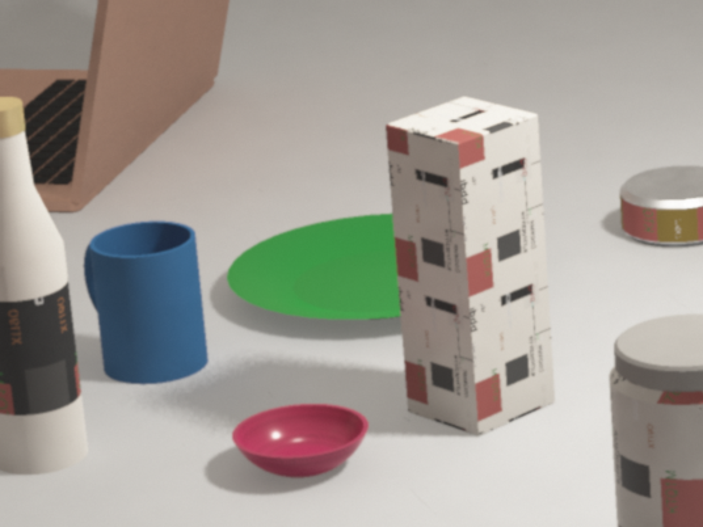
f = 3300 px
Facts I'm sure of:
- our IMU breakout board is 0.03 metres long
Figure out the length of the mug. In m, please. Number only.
0.11

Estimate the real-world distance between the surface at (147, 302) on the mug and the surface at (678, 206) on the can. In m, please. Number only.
0.41

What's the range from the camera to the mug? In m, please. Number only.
2.15

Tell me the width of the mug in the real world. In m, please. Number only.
0.07

